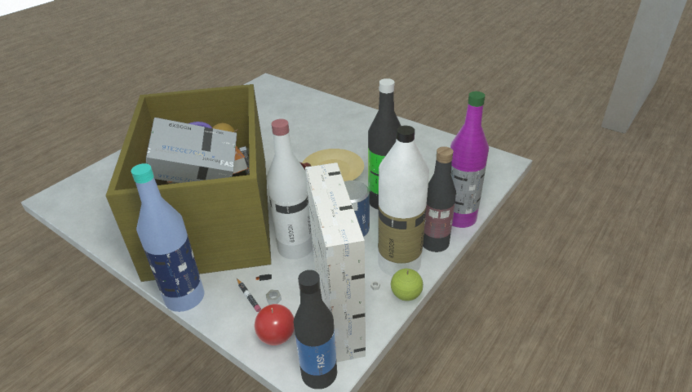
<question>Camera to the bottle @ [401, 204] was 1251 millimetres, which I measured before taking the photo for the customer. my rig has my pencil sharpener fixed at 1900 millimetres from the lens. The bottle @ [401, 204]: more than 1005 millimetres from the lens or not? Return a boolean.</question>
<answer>True</answer>
